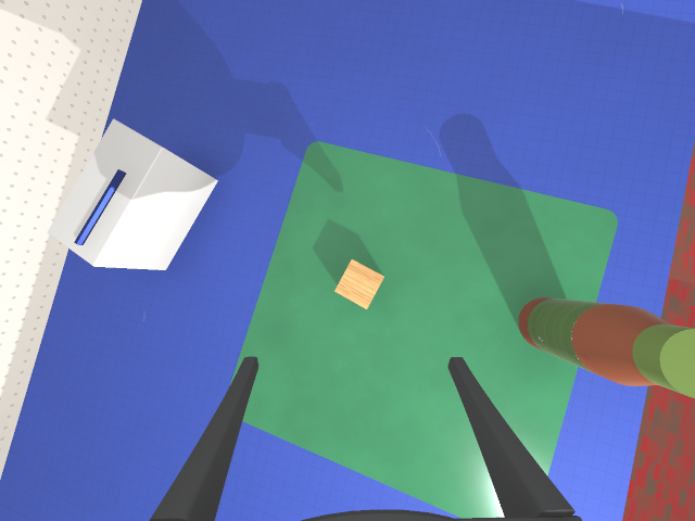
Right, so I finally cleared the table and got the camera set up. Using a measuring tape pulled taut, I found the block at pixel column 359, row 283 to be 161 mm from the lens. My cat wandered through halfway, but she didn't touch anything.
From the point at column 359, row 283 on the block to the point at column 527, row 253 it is 112 mm.
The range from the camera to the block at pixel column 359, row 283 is 161 mm.
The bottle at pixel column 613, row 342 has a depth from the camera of 103 mm.
